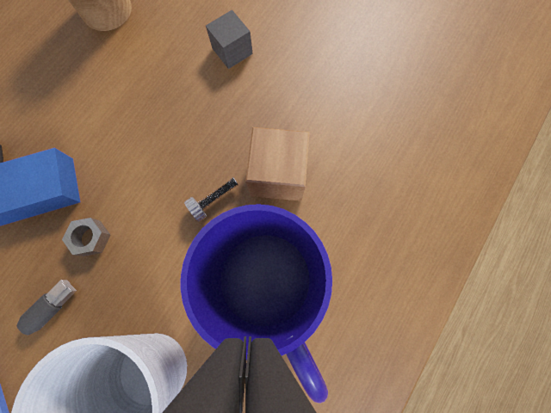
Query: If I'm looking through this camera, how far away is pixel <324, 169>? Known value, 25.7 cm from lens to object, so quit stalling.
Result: 25.7 cm.
